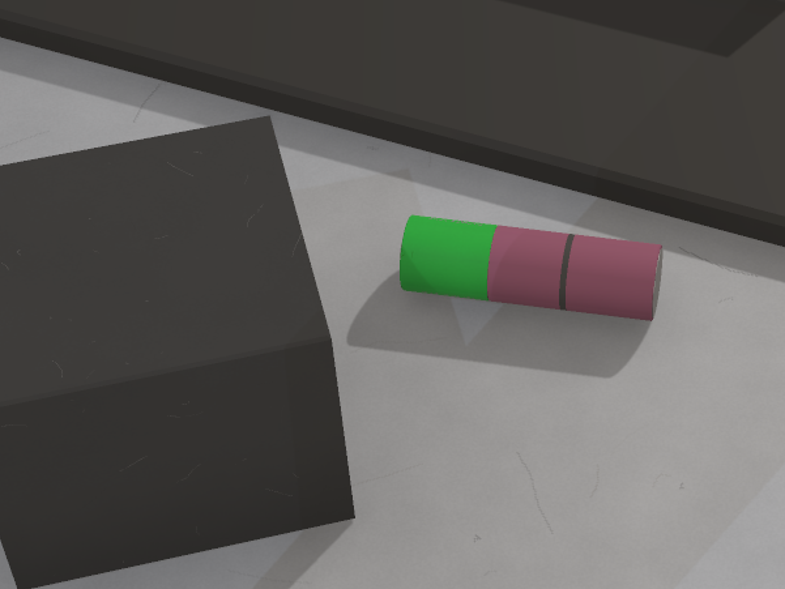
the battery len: 7.1 cm
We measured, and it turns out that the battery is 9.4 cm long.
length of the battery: 9.4 cm
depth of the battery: 79.5 cm
